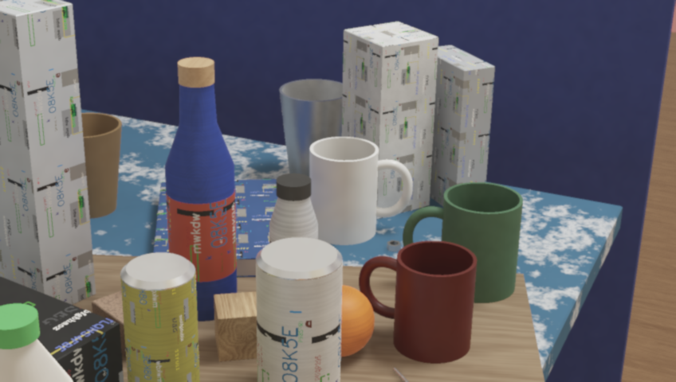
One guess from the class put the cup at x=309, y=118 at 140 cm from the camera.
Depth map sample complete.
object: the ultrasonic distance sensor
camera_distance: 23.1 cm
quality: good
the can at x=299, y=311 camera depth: 80.8 cm
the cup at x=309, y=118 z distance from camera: 120.3 cm
